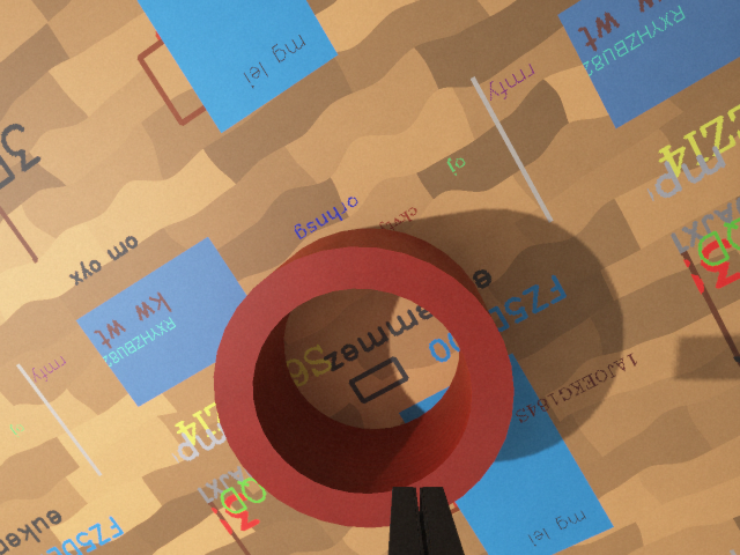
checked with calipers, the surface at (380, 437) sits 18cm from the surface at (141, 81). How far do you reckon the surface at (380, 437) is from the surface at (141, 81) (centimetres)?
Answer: The vector from the surface at (380, 437) to the surface at (141, 81) has a length of 18cm.
